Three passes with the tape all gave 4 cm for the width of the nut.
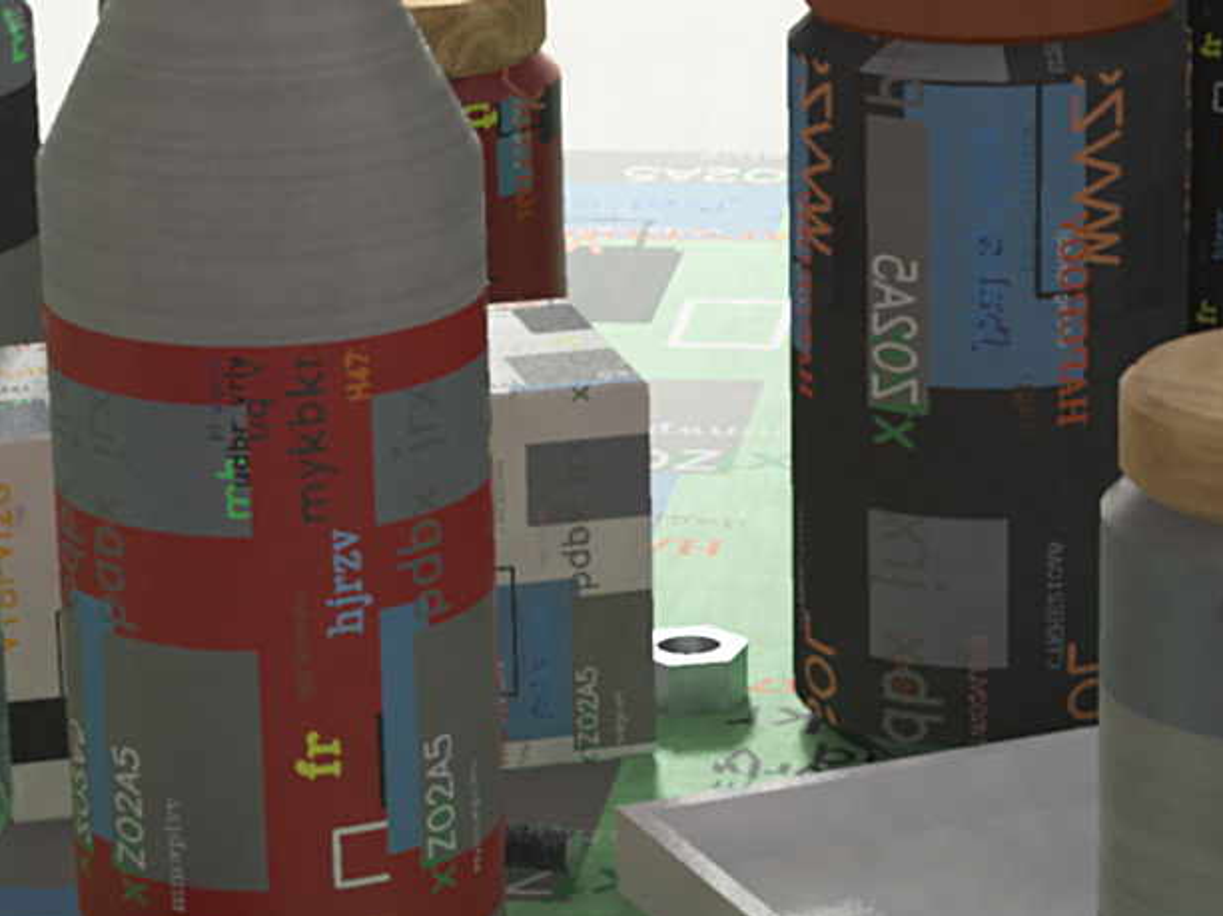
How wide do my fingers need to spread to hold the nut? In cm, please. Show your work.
True size = 4.0 cm (from the question)
Answer: 4.0 cm
